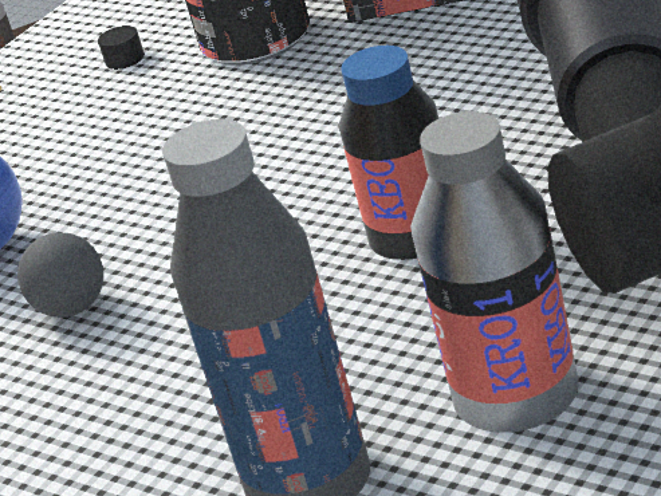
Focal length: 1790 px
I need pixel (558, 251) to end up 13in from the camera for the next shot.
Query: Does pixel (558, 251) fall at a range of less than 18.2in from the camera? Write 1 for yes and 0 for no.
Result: 0
